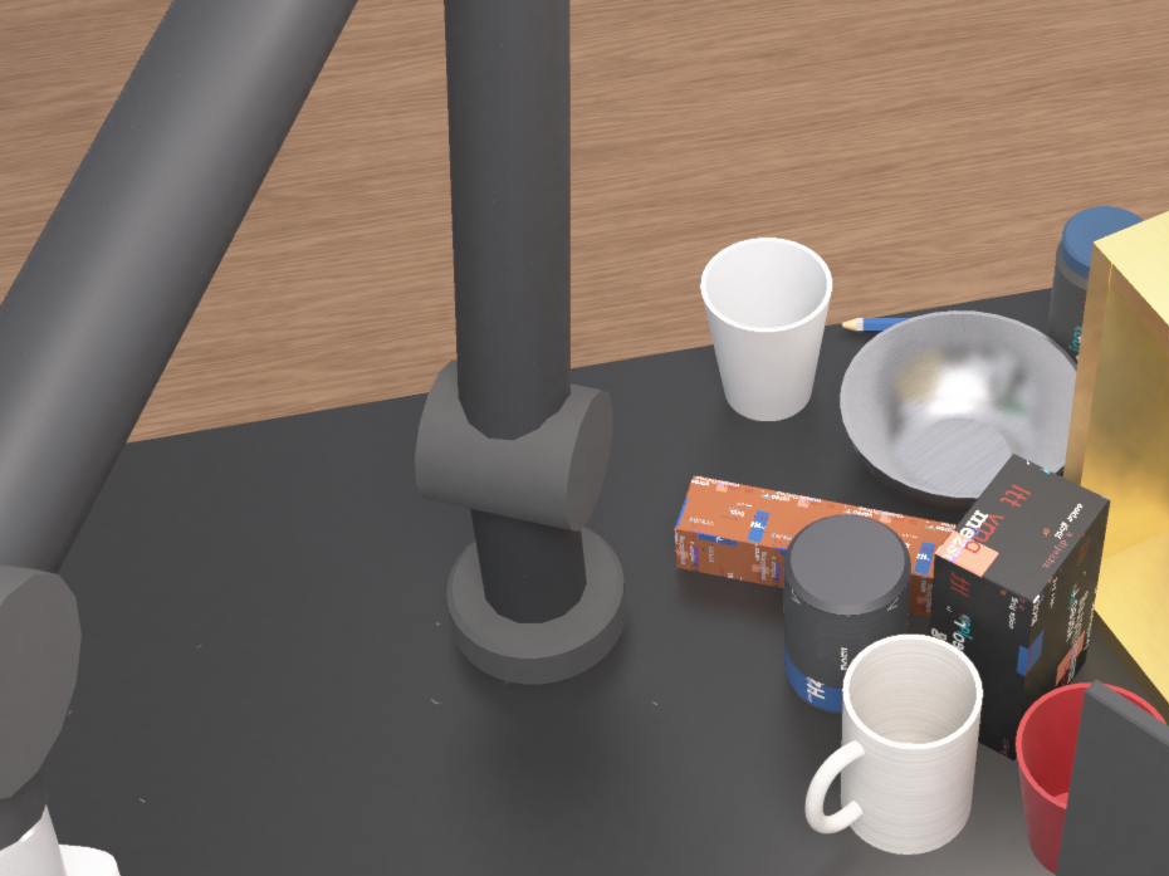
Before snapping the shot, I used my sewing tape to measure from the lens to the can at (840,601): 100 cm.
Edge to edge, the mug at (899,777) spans 6 cm.
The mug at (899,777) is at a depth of 97 cm.
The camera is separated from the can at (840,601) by 100 cm.
